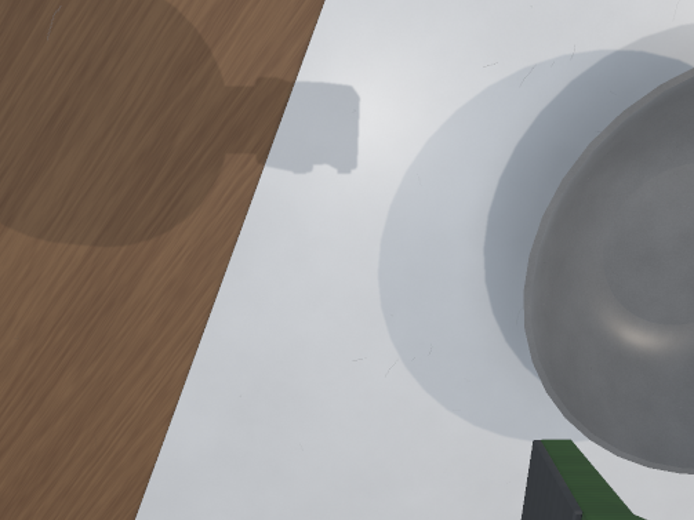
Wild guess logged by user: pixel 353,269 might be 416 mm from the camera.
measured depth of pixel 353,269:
354 mm.
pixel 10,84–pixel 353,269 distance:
177 mm.
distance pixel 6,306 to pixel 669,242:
320 mm.
